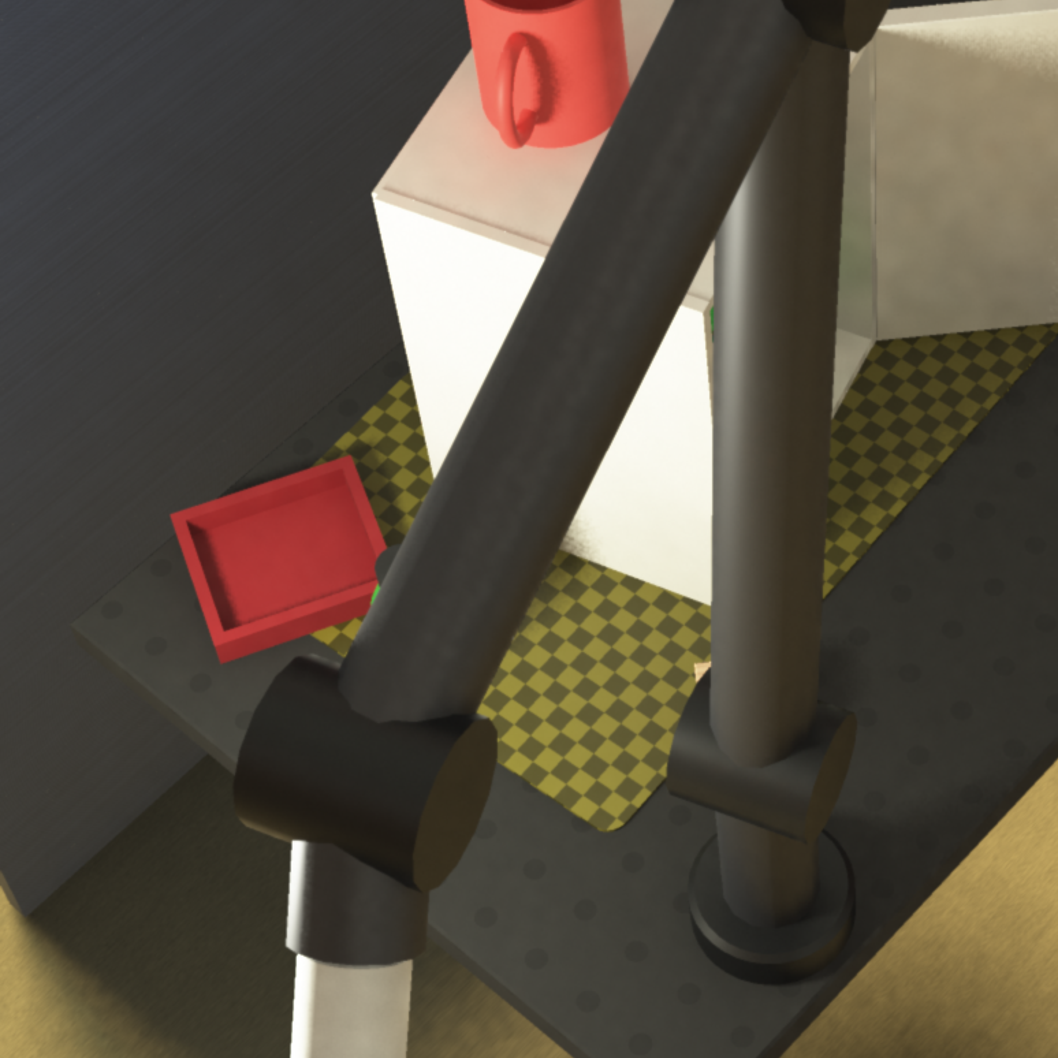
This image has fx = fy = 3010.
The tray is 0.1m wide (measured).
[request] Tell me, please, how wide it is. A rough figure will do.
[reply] 0.1m wide.
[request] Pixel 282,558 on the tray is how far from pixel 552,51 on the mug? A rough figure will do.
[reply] I get 0.4m.
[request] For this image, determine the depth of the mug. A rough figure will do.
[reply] The camera is 1.4m from the mug.
